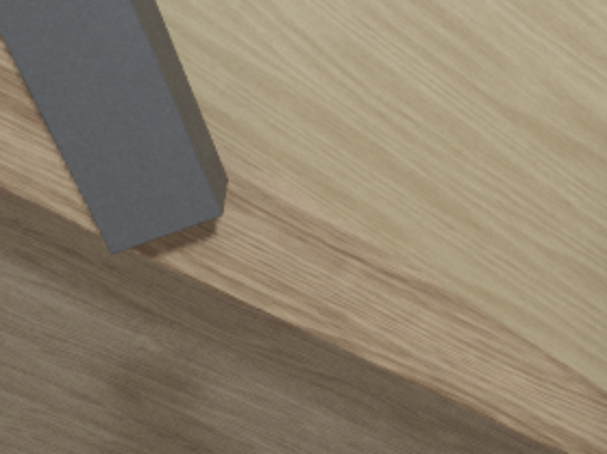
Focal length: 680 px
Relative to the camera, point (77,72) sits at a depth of 20.3 centimetres.
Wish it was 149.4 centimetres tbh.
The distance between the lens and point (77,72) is 20.3 centimetres.
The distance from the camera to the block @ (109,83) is 20.5 centimetres.
